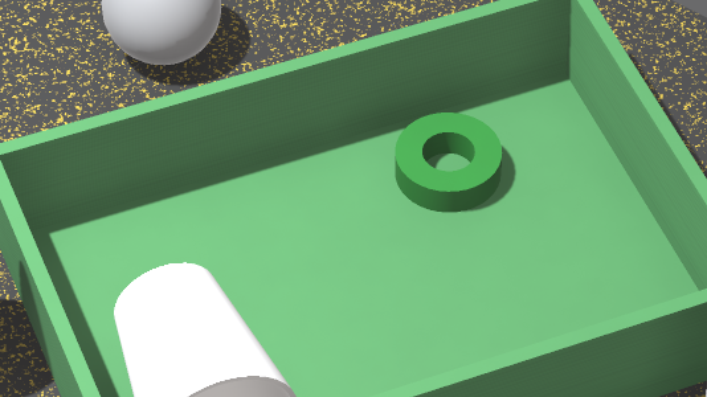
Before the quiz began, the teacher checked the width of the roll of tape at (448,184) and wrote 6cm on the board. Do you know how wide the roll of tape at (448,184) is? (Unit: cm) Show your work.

Actual span = 6.0 cm (your figure)
Answer: 6.0 cm
